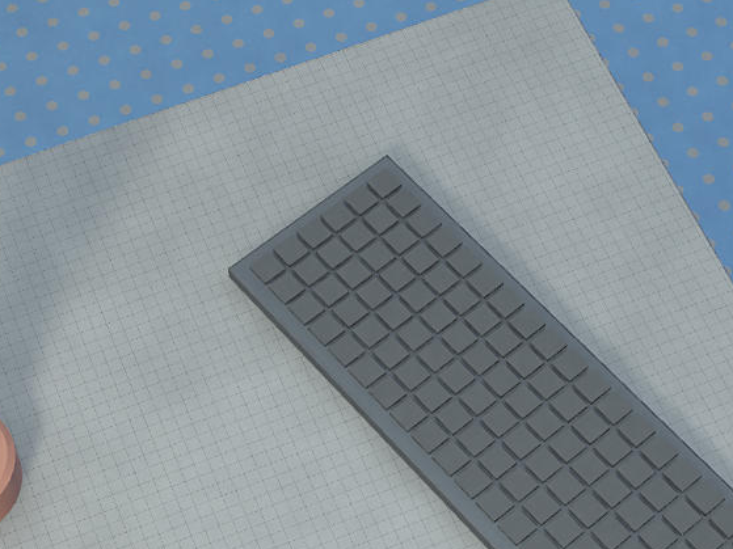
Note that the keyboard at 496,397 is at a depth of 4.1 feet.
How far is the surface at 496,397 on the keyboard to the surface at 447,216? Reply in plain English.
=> I get 0.4 feet.
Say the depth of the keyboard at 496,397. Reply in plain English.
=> 4.1 feet.
